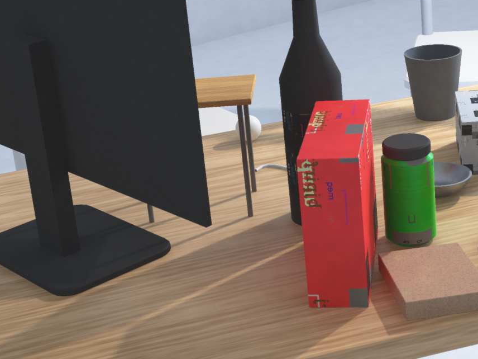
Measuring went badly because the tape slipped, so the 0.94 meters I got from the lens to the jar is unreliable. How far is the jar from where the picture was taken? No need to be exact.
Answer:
1.32 meters
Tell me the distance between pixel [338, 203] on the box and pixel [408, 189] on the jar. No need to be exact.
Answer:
0.16 meters
